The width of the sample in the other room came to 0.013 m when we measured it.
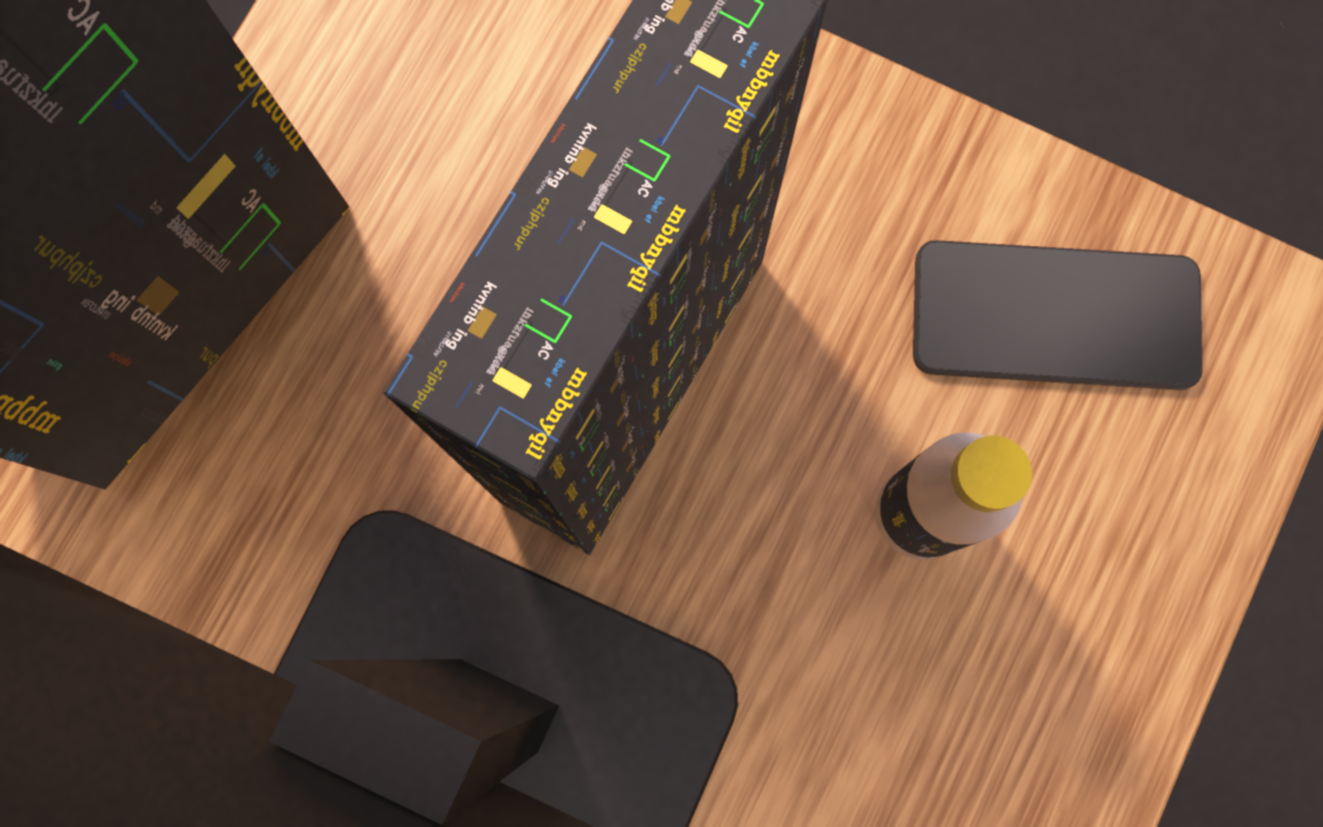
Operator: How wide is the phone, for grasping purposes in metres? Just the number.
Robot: 0.073
